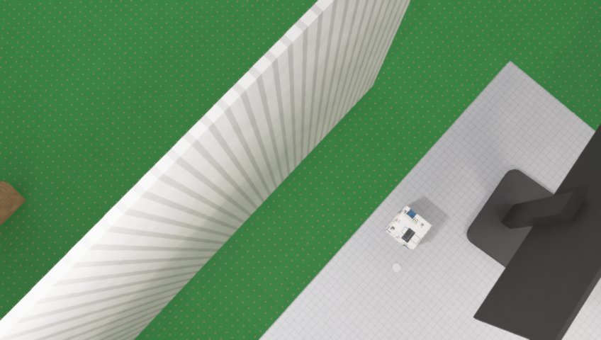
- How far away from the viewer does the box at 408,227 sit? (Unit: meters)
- 1.136 metres
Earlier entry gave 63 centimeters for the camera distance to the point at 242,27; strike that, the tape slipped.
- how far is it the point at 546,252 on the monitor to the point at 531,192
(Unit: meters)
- 0.309 metres
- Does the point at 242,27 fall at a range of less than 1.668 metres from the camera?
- no
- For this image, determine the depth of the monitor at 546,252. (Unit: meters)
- 0.933 metres
